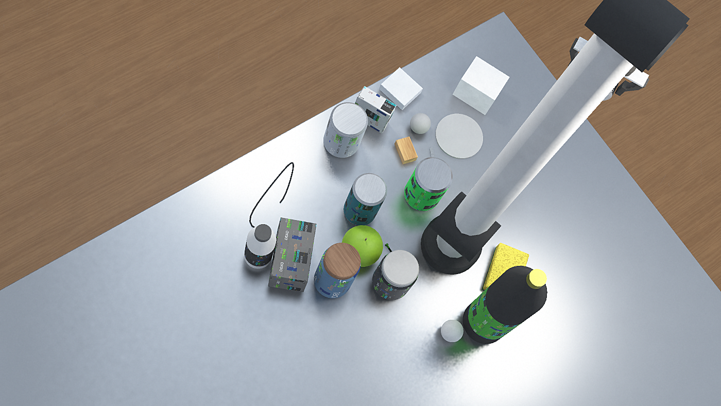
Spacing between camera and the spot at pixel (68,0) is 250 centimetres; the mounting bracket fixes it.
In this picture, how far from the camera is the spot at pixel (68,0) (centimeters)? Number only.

250

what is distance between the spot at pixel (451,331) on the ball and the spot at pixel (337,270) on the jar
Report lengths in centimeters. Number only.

24

